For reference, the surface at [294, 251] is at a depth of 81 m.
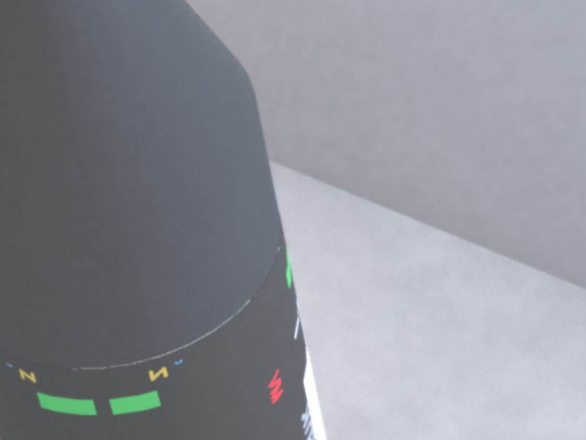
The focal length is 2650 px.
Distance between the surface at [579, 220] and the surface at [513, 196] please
Roughly 2.3 centimeters.
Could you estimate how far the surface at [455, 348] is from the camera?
Roughly 77.3 centimeters.
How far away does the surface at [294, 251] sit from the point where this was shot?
Roughly 81.4 centimeters. The 81 m figure must have the wrong number or unit.
